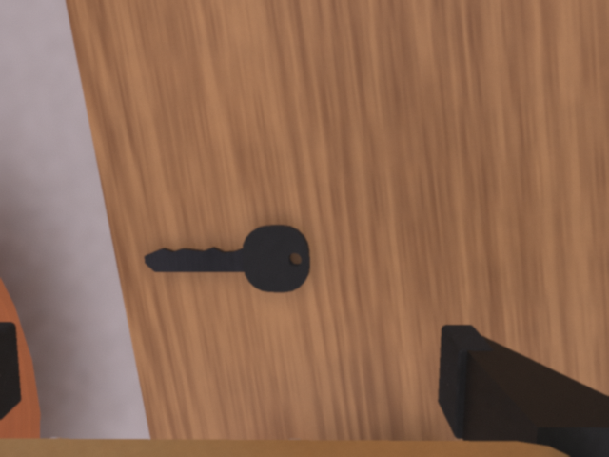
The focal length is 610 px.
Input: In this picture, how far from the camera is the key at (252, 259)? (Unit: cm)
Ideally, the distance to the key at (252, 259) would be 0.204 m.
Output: 18.4
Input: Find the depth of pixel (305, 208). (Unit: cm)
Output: 18.1
